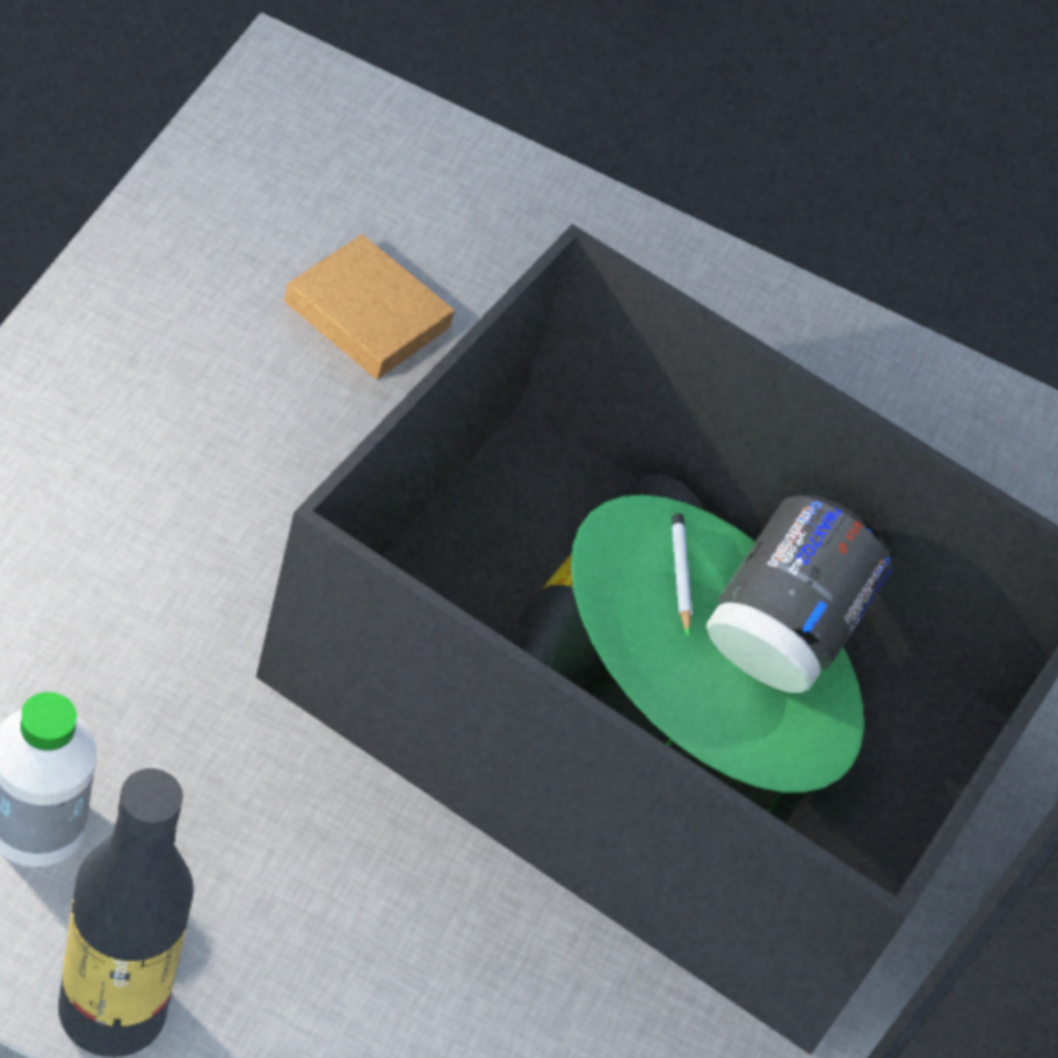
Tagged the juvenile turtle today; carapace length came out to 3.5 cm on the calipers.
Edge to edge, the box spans 9 cm.
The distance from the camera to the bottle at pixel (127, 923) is 126 cm.
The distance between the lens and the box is 171 cm.
